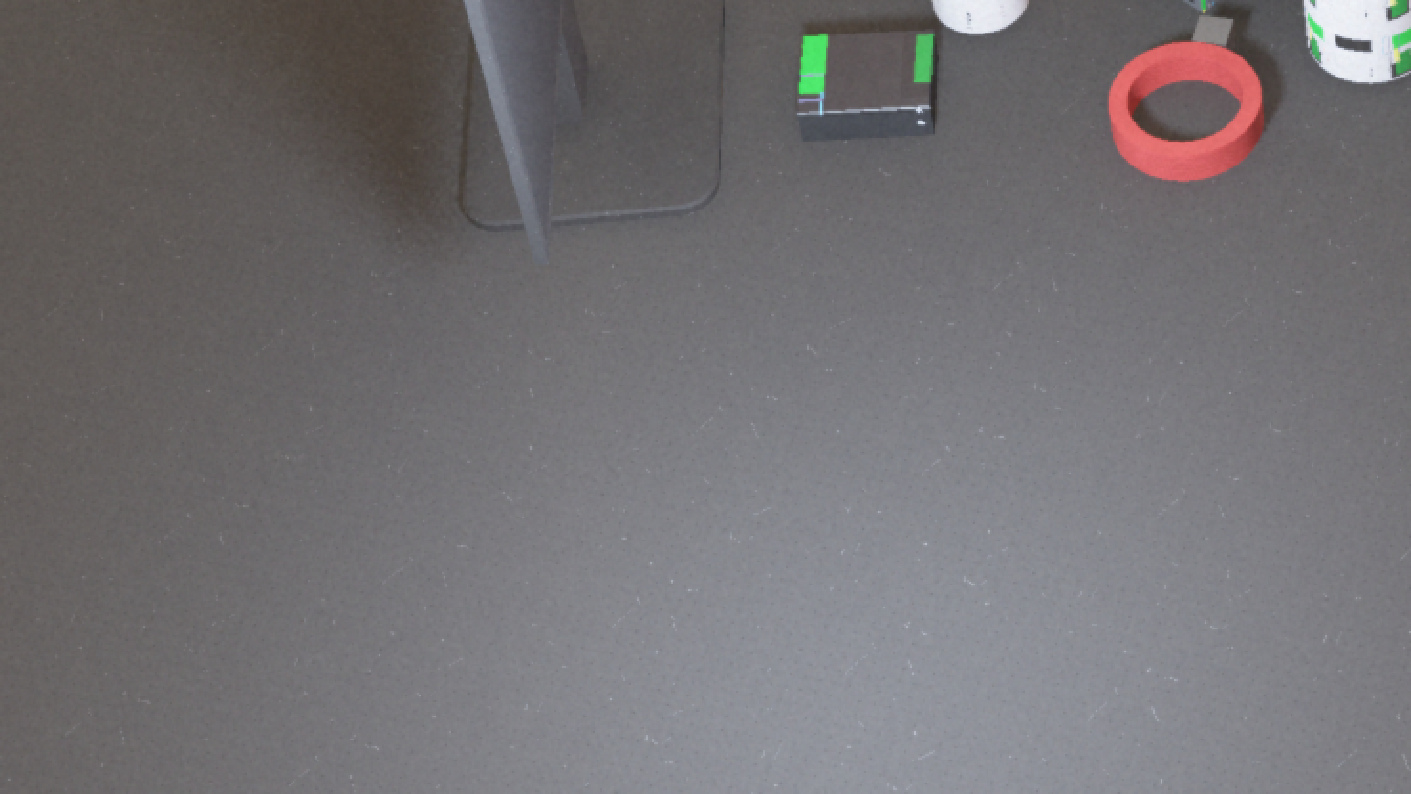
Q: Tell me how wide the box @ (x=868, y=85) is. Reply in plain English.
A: The true width of the box @ (x=868, y=85) is 0.3 feet.
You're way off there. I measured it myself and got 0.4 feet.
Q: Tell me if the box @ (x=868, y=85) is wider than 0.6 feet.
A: No
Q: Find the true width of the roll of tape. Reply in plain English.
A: The physical width of the roll of tape comes out to 0.4 feet.
